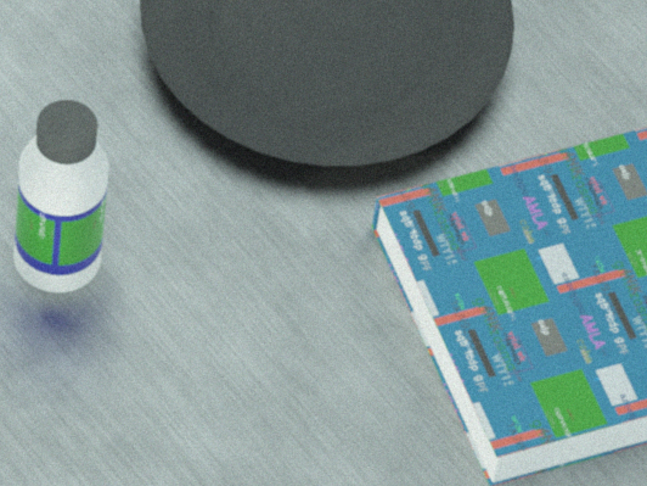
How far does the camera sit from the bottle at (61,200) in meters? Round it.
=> 2.3 m
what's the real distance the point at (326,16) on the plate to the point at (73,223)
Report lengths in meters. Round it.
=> 0.2 m
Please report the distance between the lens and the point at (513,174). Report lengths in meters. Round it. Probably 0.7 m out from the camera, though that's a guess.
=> 2.4 m
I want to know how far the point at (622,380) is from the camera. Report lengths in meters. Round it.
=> 2.3 m
